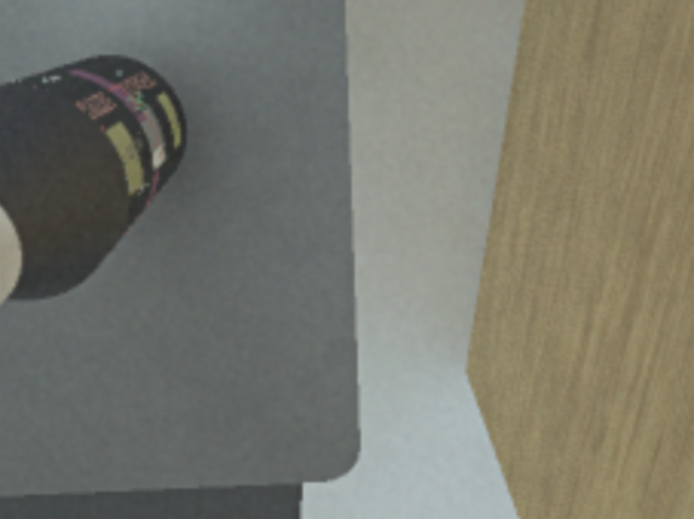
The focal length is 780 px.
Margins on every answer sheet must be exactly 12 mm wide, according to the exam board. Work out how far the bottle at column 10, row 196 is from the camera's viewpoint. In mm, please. 163
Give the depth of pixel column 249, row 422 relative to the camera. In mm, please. 336
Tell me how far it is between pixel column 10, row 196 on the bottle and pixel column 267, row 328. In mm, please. 169
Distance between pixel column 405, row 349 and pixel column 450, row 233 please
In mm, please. 185
